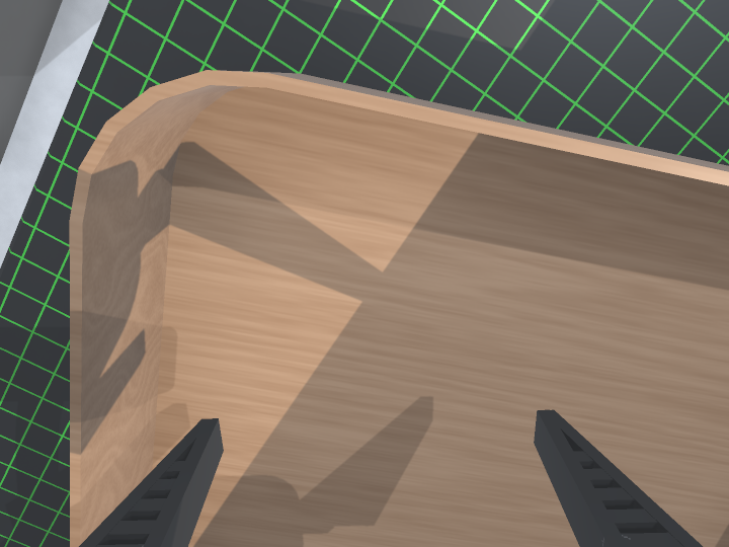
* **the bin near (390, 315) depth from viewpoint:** 18cm.
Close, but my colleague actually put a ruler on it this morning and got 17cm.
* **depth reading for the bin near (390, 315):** 17cm.
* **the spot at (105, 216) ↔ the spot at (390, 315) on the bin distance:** 9cm.
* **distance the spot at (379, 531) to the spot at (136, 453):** 10cm.
